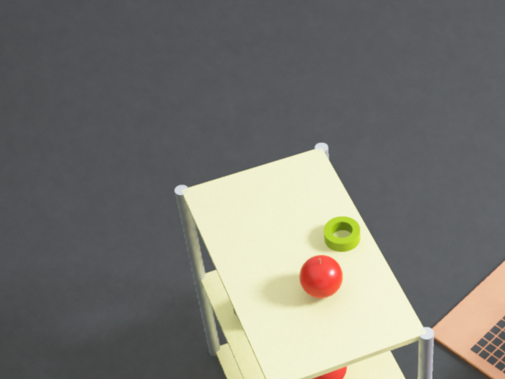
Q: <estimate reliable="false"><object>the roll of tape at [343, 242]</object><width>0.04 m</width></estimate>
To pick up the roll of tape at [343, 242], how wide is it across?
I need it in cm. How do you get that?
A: Distance ≈ 173.5 cm
Edges: (324, 233), (360, 233)
Apparent size = 360 - 324 = 36 px
Focal length ≈ 1170 px
Actual size = distance * apparent size / focal length = 173.5 * 36 / 1170 = 5.3 cm
